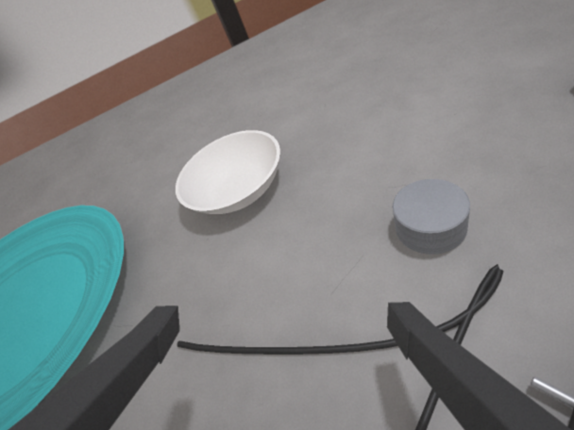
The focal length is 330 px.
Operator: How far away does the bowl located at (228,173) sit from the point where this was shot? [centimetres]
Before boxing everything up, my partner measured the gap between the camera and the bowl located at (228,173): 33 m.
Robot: Roughly 32.7 centimetres. The 33 m figure must have the wrong number or unit.
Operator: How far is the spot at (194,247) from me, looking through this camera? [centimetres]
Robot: It's 28.2 centimetres away.
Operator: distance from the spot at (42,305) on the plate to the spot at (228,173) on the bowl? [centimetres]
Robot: 20.2 centimetres
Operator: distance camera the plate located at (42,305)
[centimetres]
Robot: Somewhere near 29 centimetres.
